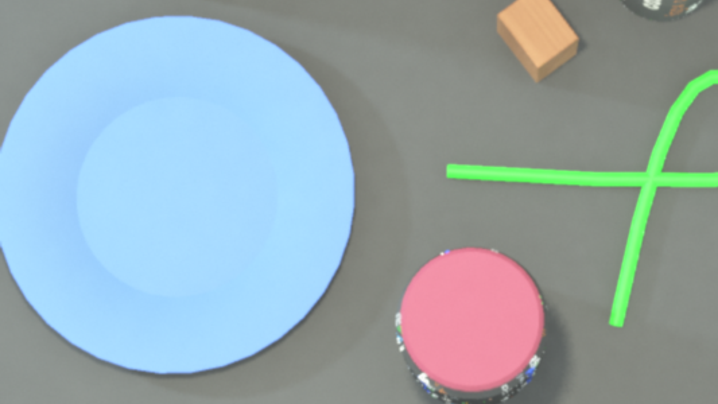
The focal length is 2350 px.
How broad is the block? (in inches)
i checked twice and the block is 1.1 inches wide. 1.1
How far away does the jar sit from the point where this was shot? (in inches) 38.2
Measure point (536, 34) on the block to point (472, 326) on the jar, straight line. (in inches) 5.9
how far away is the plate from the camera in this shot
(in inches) 42.2
